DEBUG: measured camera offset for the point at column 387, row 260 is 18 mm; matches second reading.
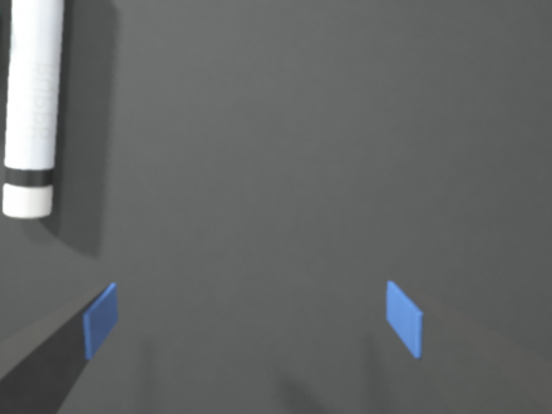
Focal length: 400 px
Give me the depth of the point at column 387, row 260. 18 mm can't be right. It looks like about 18.2 cm.
